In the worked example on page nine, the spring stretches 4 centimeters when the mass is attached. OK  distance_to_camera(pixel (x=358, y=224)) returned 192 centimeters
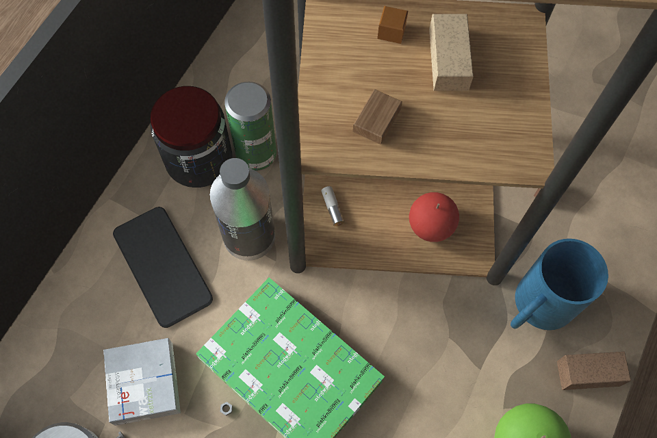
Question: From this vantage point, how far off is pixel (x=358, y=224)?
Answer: That's given as 192 centimeters.

